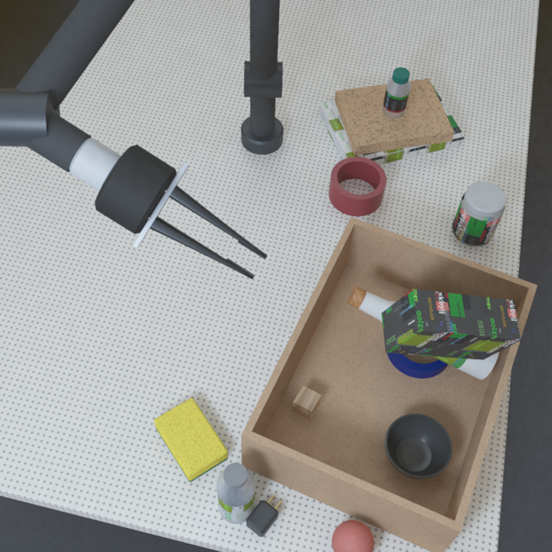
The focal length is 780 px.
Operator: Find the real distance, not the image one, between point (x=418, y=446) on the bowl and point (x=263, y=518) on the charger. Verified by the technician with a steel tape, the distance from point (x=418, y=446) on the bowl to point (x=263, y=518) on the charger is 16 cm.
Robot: According to the information above, 16 cm.
